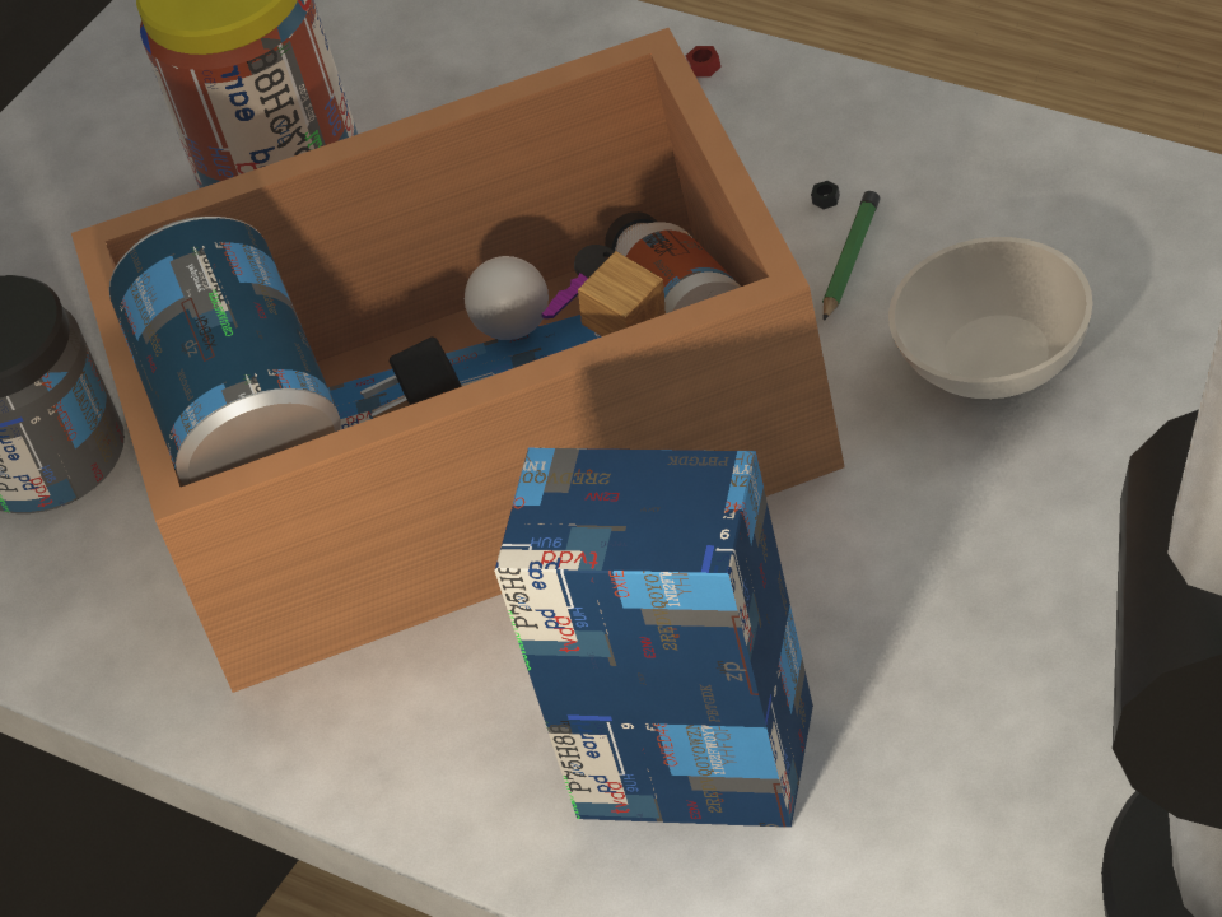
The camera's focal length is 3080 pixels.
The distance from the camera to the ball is 1.45 m.
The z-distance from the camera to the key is 1.47 m.
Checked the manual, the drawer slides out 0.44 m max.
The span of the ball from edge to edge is 0.04 m.
